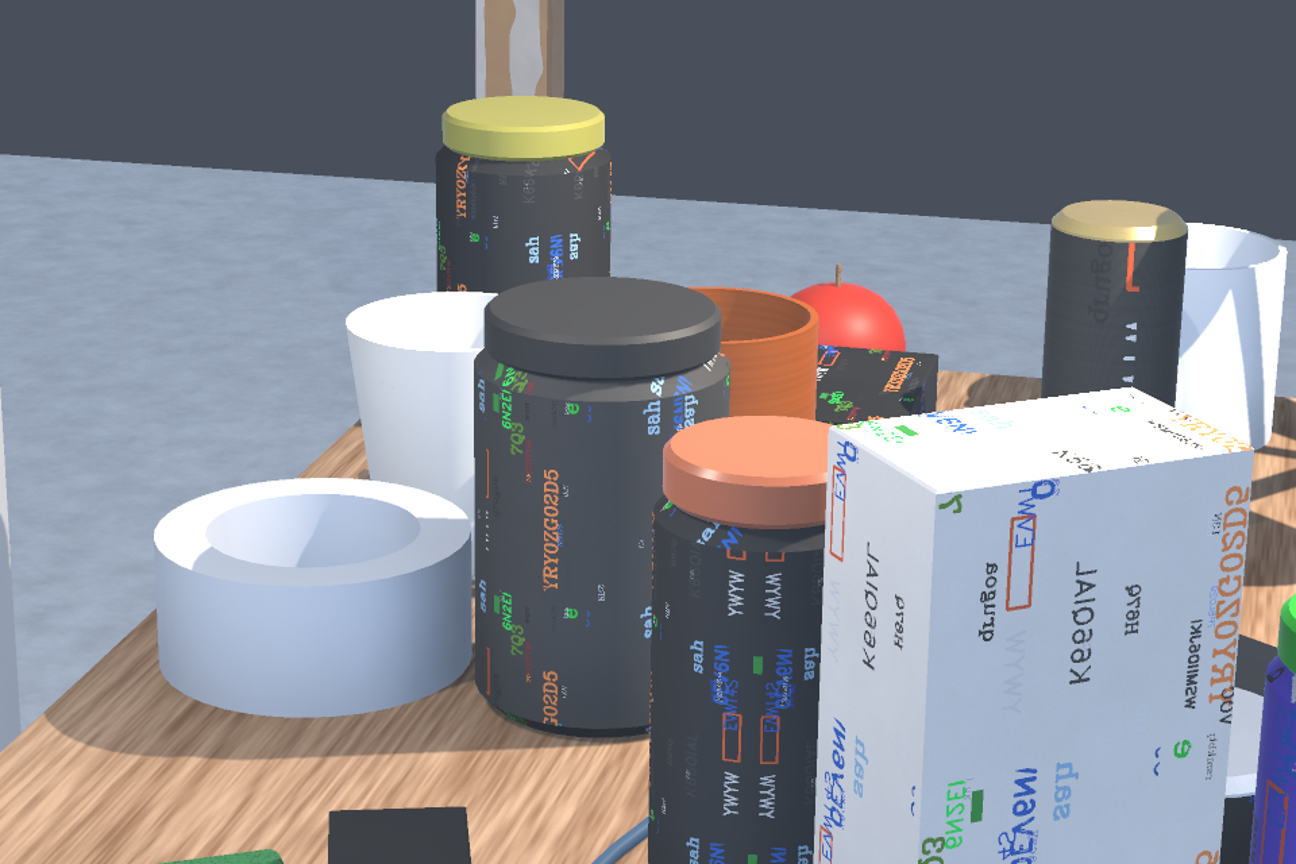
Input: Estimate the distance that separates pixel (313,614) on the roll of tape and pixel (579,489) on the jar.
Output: It's about 10.6 cm.
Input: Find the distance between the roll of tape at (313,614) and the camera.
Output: Depth: 95.5 cm.
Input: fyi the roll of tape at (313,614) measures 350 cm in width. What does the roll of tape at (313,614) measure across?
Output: Roughly 10.9 cm. The 350 cm figure must have the wrong number or unit.
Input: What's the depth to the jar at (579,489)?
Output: Estimated at 92.1 cm.
